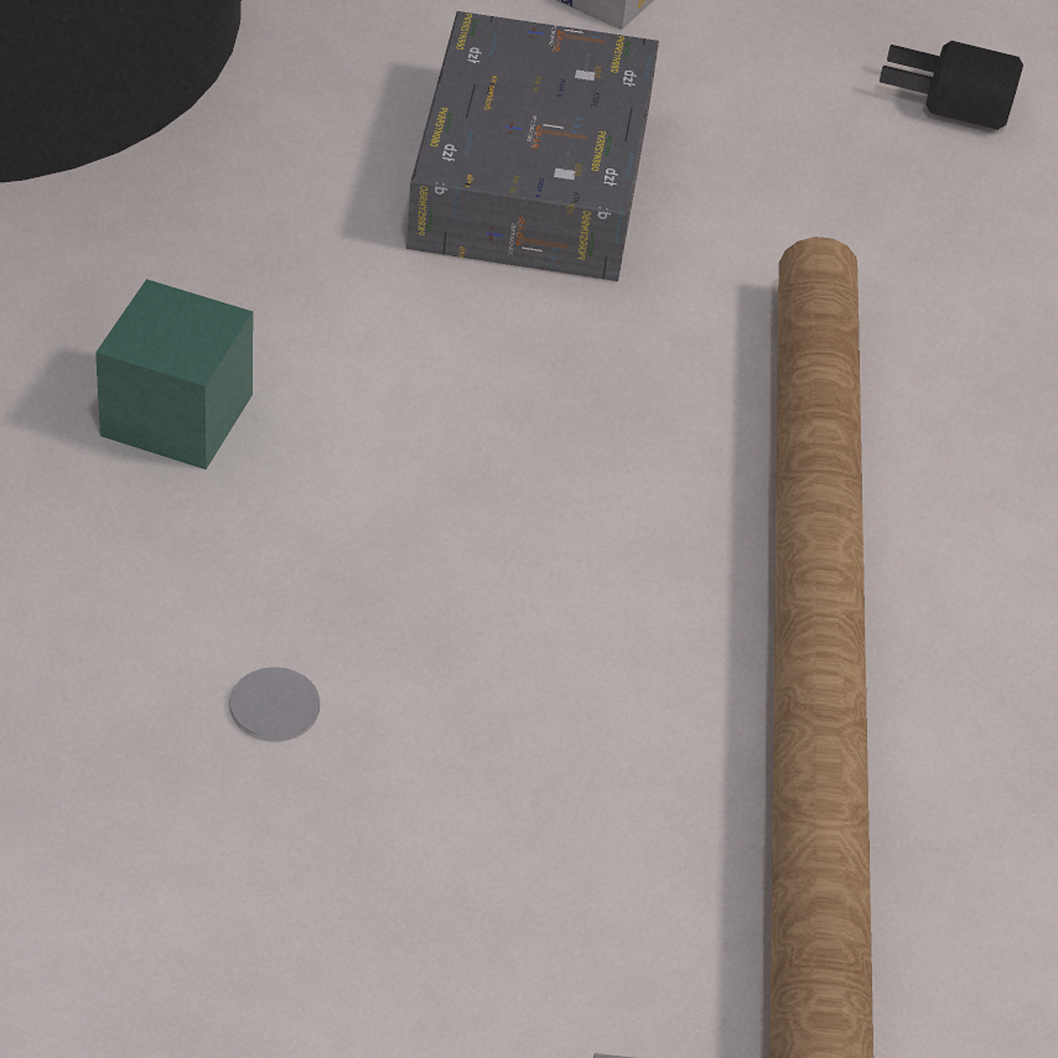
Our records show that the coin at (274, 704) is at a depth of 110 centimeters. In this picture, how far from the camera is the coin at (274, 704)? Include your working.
Distance ≈ 110.0 cm (from the question)
No estimate is needed, so the answer is 110.0 cm.
